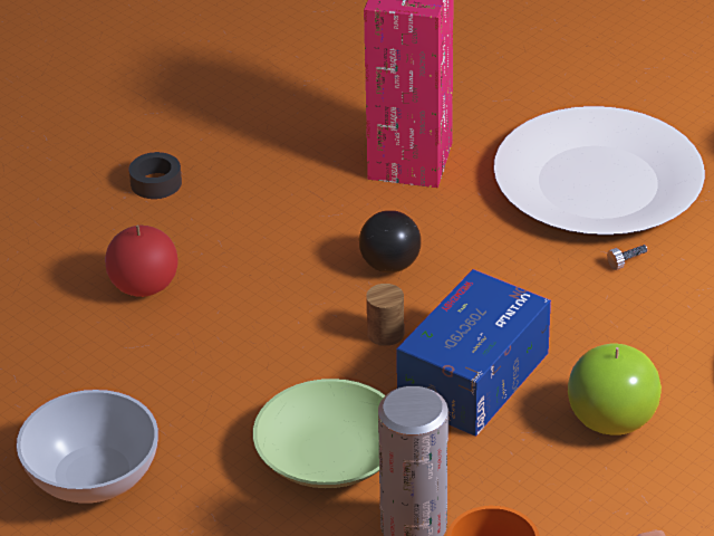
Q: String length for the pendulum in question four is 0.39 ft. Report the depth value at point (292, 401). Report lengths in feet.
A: ~6 ft
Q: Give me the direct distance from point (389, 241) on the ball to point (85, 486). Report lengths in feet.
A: ~1.3 ft
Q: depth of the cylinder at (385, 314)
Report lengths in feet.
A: ~6.1 ft
